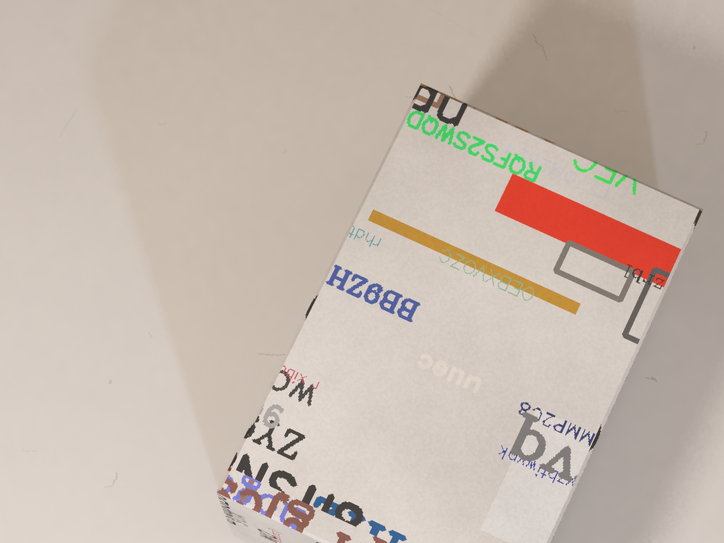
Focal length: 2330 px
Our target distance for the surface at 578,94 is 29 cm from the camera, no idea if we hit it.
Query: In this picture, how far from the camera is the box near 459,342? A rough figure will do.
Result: 56 cm.
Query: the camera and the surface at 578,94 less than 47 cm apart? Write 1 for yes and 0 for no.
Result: 0
